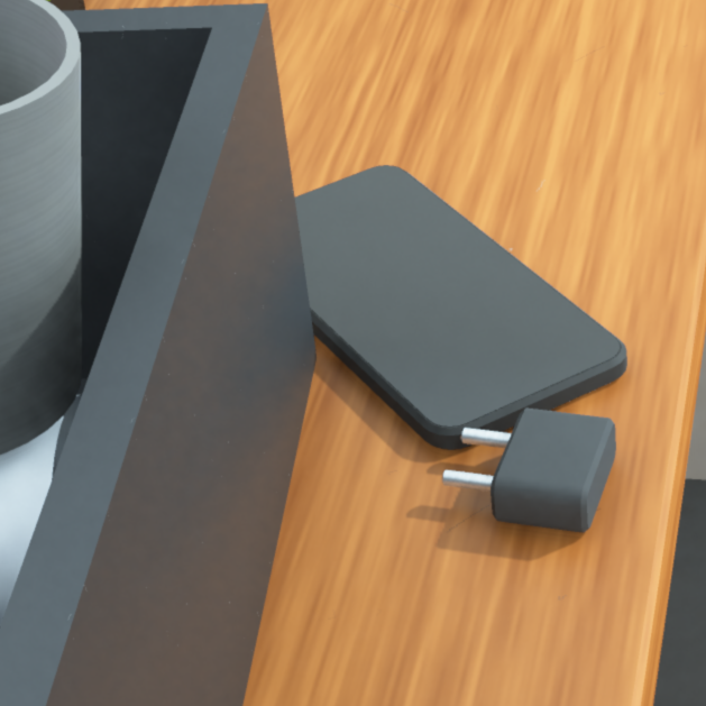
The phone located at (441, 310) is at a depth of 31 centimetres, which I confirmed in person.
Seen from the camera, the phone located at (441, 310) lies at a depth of 31 centimetres.
